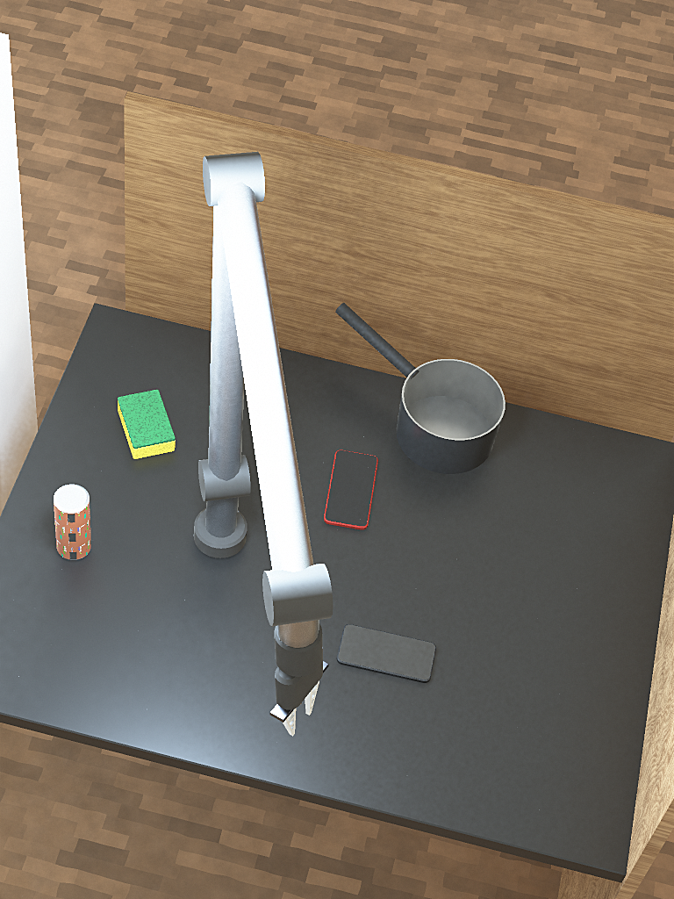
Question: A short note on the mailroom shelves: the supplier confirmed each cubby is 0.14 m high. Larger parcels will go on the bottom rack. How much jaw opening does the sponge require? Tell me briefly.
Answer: Roughly 0.07 m.

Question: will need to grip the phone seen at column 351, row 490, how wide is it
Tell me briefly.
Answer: I'd put it at 0.07 m.

